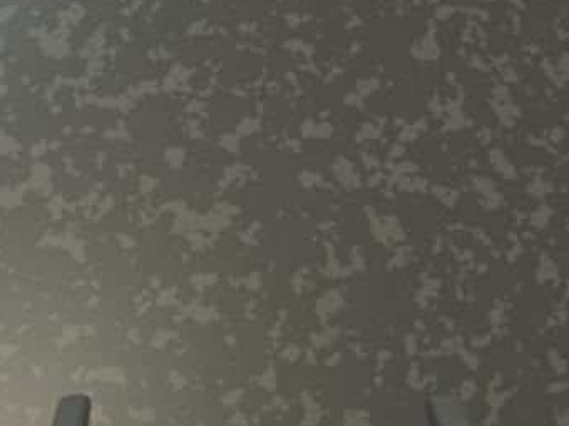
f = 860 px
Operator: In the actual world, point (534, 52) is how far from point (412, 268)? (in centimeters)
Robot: Approximately 10.8 cm.
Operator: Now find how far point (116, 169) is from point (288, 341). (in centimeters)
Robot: Around 8.6 cm.
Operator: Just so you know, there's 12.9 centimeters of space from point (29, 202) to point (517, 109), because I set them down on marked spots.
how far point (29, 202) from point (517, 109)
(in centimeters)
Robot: It comes to 12.9 cm.
